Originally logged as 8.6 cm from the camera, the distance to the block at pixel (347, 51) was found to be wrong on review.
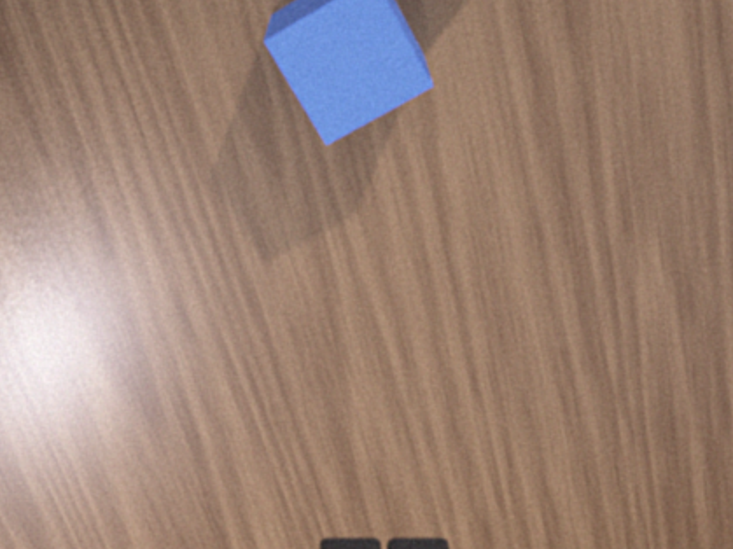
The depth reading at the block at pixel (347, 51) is 22.4 cm.
